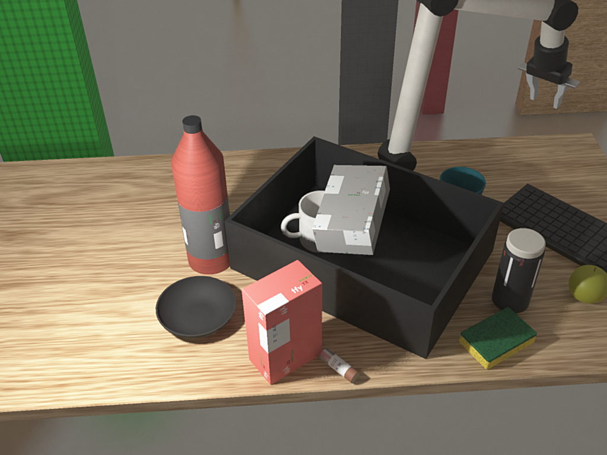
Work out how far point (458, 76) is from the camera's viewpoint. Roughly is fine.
about 364 cm
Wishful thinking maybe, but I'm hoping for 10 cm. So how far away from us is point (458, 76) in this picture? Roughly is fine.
about 364 cm
